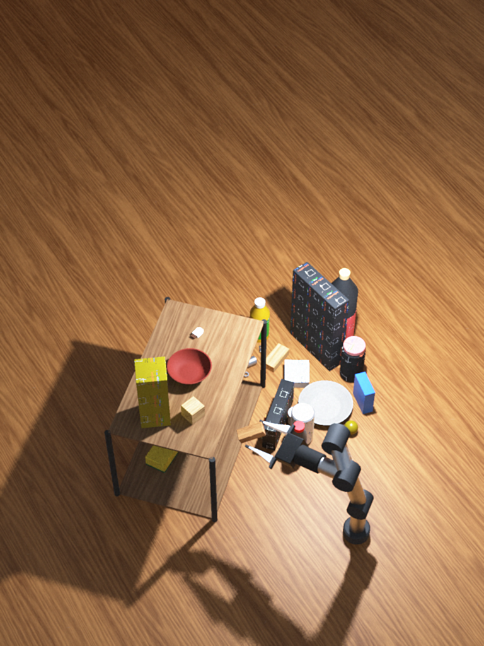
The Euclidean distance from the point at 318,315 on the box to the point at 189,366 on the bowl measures 0.46 m.
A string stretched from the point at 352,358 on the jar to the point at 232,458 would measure 0.45 m.
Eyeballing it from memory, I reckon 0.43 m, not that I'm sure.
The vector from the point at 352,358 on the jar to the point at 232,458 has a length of 0.45 m.
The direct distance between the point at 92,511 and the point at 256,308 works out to 0.76 m.
